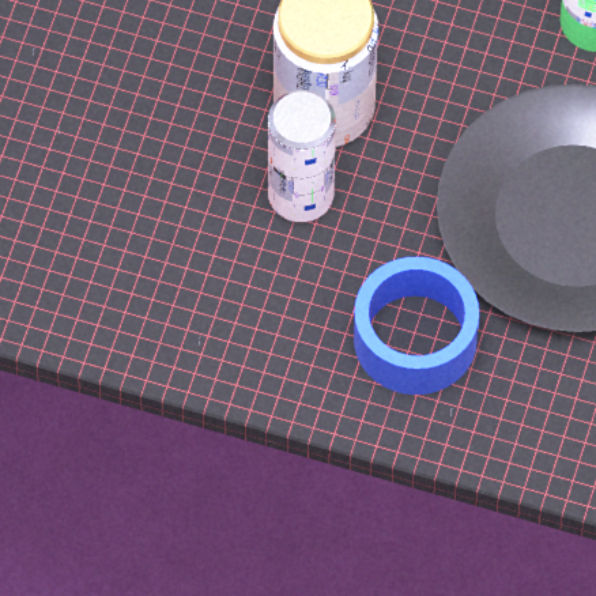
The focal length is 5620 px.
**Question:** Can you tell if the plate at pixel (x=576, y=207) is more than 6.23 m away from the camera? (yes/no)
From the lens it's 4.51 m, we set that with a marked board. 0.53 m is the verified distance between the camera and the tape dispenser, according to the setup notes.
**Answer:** No.

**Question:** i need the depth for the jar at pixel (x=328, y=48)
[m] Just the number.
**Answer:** 4.4

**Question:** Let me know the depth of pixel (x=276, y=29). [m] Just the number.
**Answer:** 4.43

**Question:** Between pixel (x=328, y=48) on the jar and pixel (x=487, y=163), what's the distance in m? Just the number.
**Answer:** 0.19

